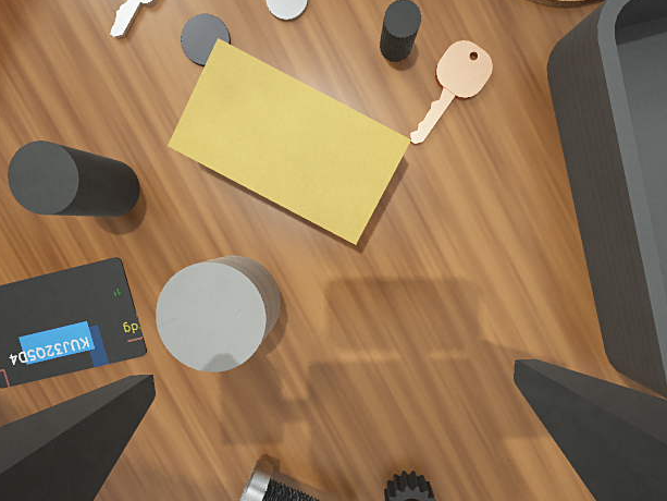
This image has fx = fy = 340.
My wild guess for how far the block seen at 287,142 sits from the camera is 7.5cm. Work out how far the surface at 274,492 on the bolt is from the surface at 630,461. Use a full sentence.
The 3D distance between the surface at 274,492 on the bolt and the surface at 630,461 comes to 15.9cm.
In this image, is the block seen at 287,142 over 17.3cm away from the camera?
No
